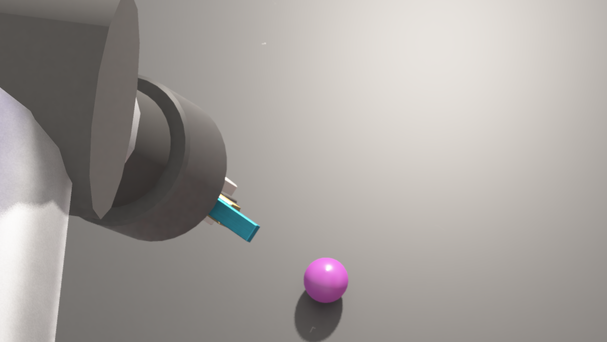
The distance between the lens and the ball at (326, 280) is 1.06 m.
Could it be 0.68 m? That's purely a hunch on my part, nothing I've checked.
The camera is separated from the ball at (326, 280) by 1.06 m.
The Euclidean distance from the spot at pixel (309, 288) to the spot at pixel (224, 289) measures 0.06 m.
